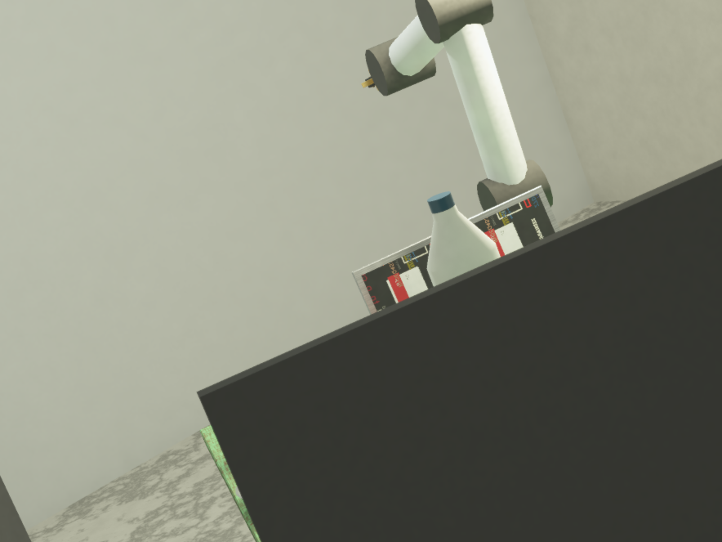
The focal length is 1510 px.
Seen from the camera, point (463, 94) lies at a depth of 2.22 metres.
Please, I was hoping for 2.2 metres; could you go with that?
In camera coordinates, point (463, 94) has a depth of 2.22 metres.
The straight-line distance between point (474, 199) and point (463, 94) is 3.32 metres.
